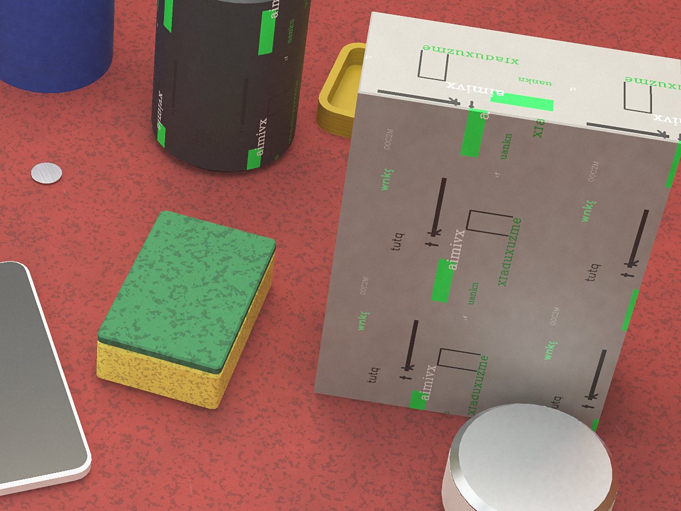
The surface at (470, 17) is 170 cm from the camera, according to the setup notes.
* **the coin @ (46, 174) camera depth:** 148.3 cm
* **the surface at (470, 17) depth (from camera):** 170 cm
